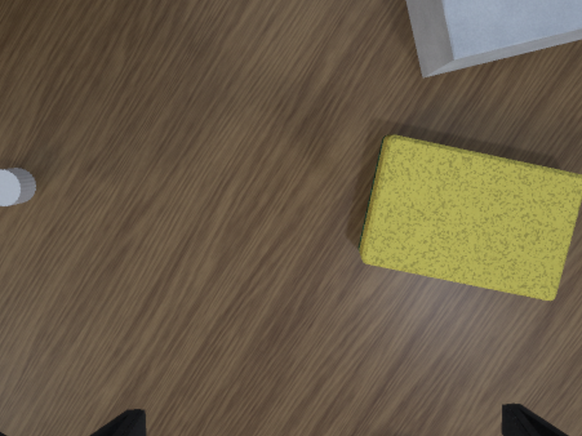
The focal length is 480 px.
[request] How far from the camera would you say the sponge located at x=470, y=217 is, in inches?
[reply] Around 9.6 in
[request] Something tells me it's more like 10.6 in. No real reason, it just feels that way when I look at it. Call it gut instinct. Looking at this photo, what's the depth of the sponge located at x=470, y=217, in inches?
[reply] Around 9.6 in
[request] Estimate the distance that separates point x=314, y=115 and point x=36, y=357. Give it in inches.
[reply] Around 8.5 in
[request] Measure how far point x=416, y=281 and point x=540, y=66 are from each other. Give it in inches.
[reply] Around 5.5 in
